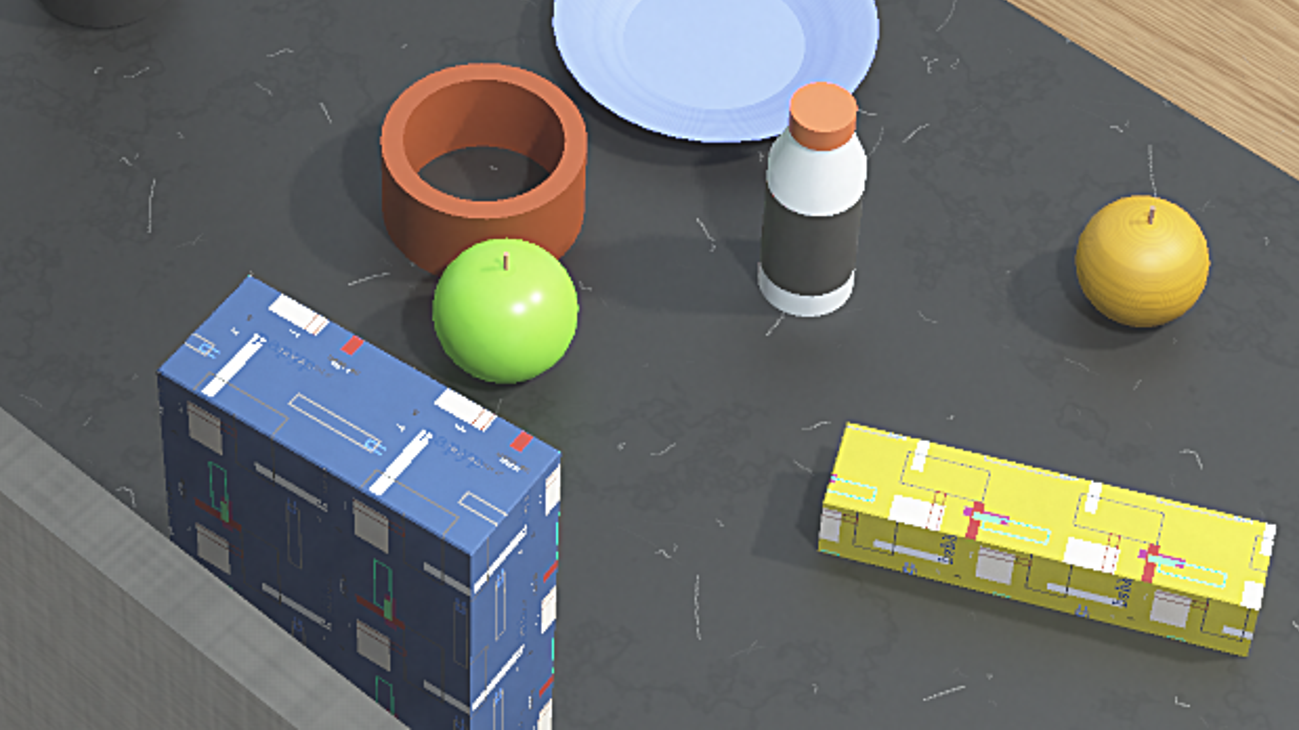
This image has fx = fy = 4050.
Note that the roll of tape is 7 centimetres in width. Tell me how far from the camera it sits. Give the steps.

Real size = 7.0 cm (your figure)
Edges: (382, 169), (584, 169)
Size in pixels = 584 − 382 = 202 px
Distance from the camera = focal length × real size ÷ size in pixels = 4050 × 7.0 ÷ 202 = 140.3 cm
